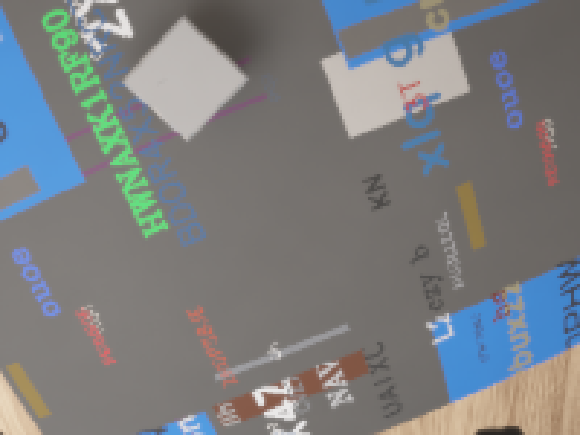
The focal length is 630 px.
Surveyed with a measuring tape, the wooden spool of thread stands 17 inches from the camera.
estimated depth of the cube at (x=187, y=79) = 9.6 inches.
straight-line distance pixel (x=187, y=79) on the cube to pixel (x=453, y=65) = 5.3 inches.
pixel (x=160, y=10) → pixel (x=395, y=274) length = 6.9 inches.
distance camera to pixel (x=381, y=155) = 12 inches.
